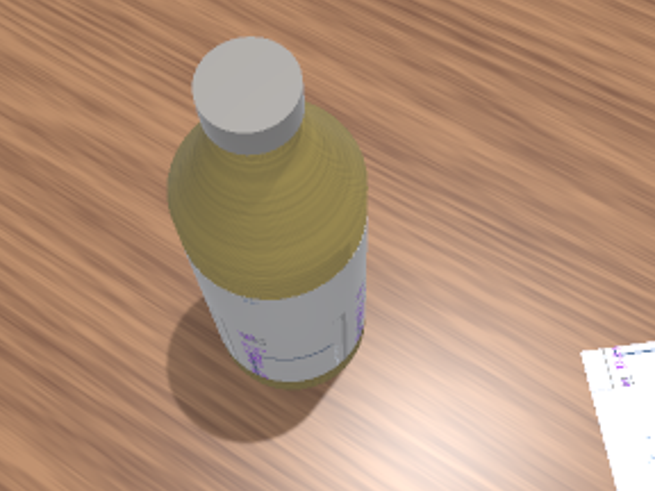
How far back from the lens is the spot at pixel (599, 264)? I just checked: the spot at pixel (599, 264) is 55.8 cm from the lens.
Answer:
55.8 cm, as you mentioned.
